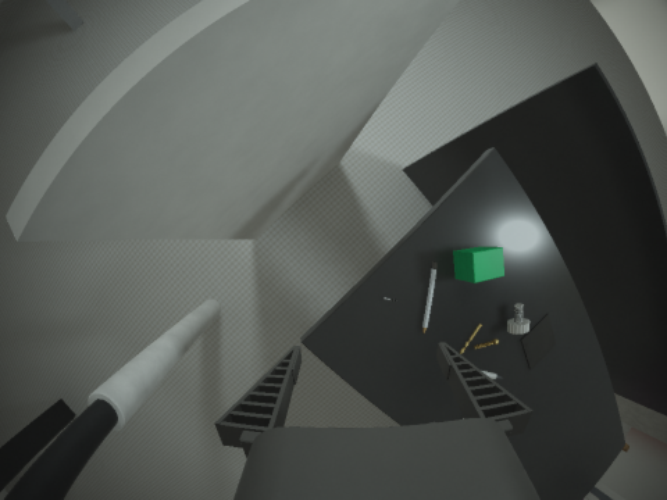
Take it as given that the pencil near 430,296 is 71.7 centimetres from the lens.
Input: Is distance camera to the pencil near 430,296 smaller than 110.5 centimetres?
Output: yep
